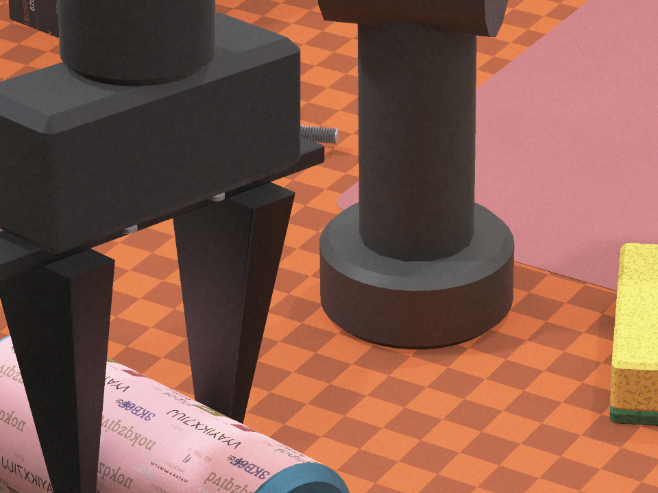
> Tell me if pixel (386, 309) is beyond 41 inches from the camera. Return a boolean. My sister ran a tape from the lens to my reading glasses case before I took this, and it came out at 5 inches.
true
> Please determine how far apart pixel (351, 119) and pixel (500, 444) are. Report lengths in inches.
approx. 11 inches
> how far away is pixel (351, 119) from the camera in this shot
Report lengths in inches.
approx. 59 inches
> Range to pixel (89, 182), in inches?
approx. 34 inches
